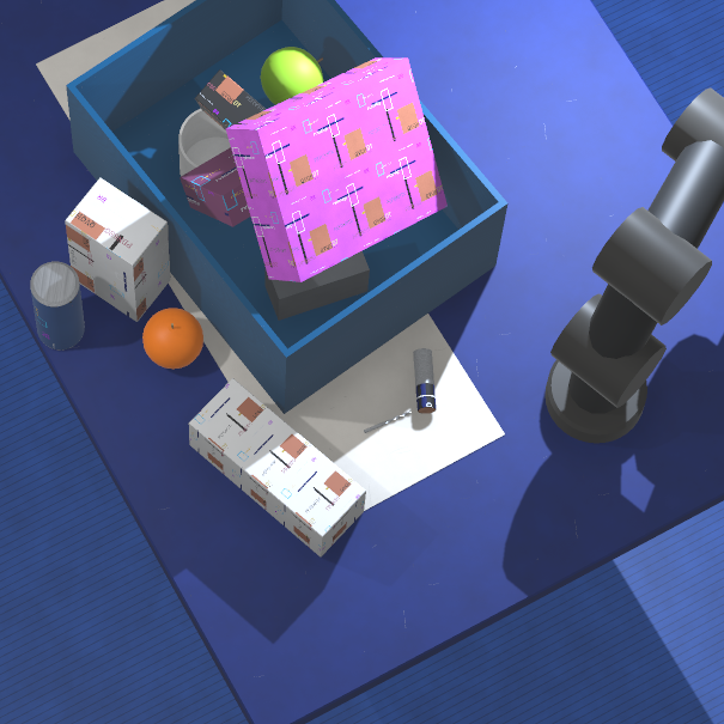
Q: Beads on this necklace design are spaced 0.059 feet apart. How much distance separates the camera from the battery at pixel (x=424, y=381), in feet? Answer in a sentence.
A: It's roughly 11.3 feet from the lens.
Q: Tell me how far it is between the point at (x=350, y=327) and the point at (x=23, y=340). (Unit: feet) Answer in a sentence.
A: They're about 4 feet apart.
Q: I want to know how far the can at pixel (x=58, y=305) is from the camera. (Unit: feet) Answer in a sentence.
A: That's 11 feet.
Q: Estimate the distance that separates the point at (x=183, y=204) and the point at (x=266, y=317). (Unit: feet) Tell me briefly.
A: Roughly 0.6 feet in a straight line.
